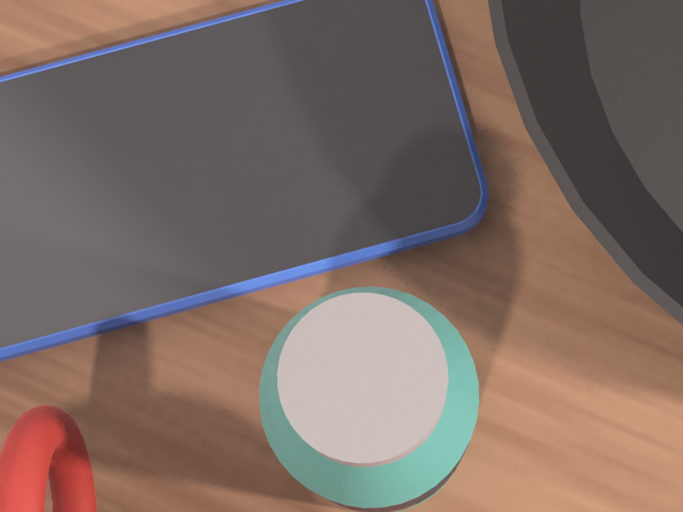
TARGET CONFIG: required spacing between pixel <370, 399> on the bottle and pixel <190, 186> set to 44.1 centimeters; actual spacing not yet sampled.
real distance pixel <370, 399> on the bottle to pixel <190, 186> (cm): 12.4
